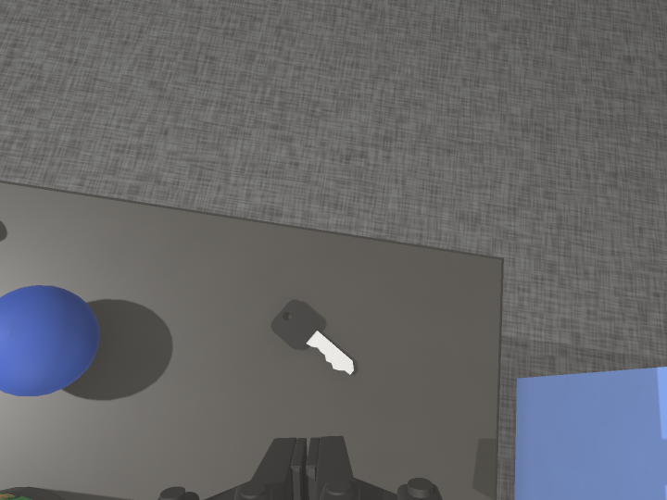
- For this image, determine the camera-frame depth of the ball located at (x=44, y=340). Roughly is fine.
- approx. 17 cm
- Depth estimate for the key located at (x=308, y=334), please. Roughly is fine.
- approx. 21 cm
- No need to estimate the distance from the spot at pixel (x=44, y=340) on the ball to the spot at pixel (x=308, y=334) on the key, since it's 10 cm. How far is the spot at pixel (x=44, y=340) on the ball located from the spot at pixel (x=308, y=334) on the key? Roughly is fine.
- 10 cm
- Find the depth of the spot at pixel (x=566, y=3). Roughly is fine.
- approx. 118 cm
